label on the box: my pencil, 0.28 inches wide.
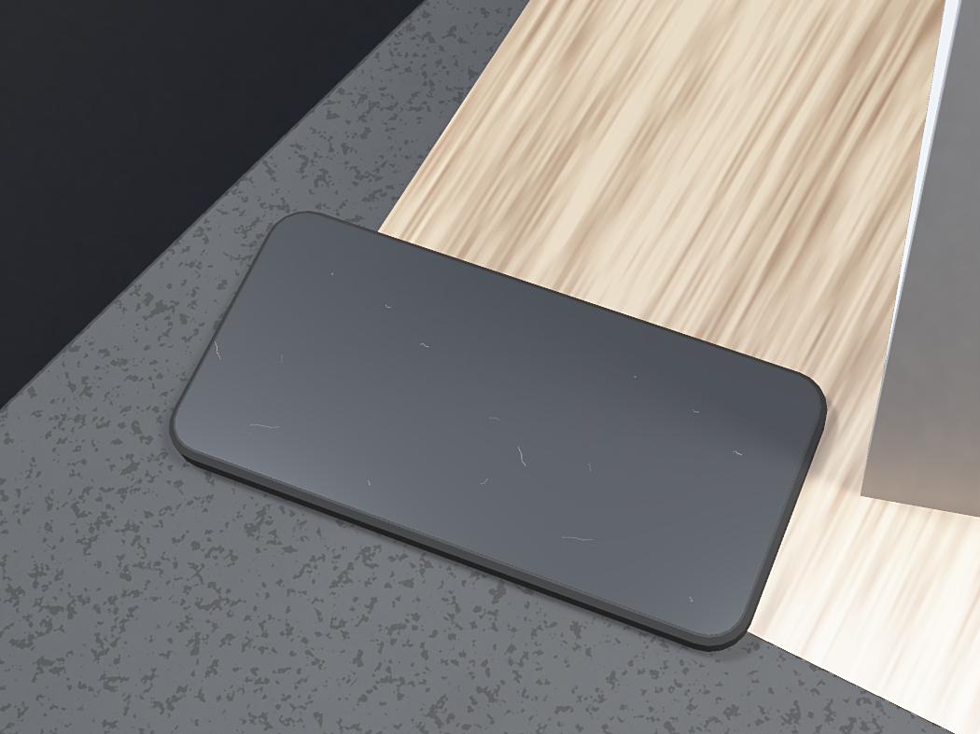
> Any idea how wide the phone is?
2.8 inches
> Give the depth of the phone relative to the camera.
16.5 inches
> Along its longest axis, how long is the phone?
5.8 inches
